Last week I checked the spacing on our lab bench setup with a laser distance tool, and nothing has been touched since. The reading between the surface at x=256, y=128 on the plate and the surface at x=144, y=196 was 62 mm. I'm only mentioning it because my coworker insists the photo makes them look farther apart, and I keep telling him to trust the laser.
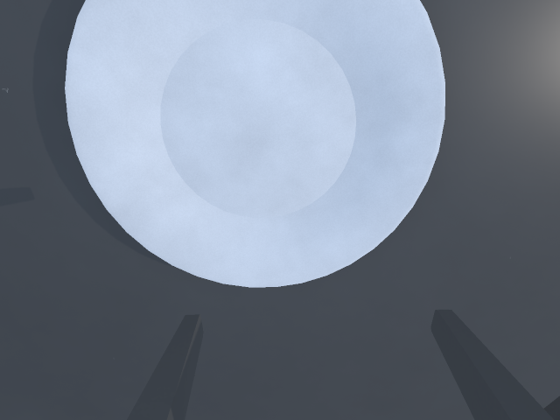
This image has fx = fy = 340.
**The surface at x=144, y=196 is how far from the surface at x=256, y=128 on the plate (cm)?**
6.2 cm

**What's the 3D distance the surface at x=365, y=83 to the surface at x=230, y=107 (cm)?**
roughly 5.9 cm

